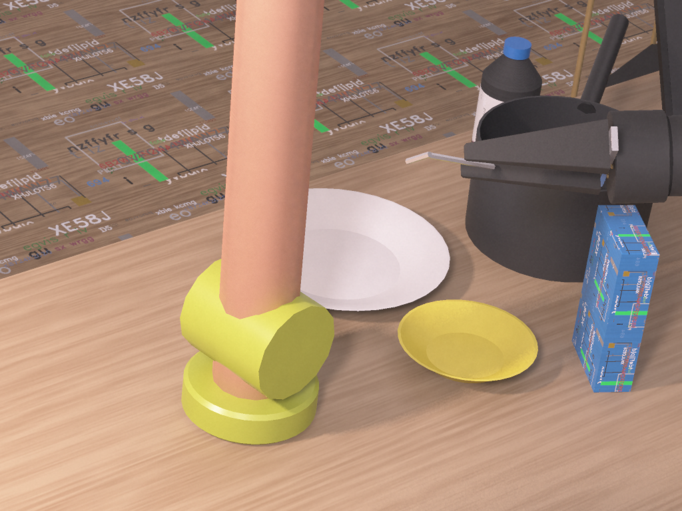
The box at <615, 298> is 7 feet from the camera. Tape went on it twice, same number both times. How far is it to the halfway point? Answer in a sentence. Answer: That would be 3.5 feet.
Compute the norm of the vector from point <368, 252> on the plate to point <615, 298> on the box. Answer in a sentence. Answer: I get 1 foot.
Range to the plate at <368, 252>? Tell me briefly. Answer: 7.7 feet from the camera.
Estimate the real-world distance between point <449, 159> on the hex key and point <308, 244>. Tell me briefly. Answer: Straight line: 1.4 feet.
